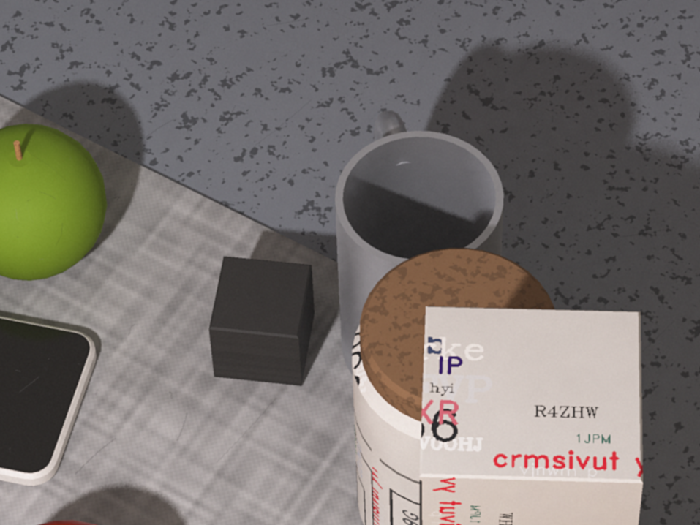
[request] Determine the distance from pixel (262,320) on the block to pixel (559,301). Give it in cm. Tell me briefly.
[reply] Taking depth into account, pixel (262,320) on the block and pixel (559,301) are 13.5 cm apart.
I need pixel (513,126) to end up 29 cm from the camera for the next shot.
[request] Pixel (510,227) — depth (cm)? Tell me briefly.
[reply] The distance from the camera to pixel (510,227) is 126.3 cm.
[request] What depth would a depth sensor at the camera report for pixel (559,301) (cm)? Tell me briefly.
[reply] The z-distance from the camera to pixel (559,301) is 124 cm.
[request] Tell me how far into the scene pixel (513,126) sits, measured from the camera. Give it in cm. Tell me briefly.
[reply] Relative to the camera, pixel (513,126) sits at a depth of 129.5 cm.
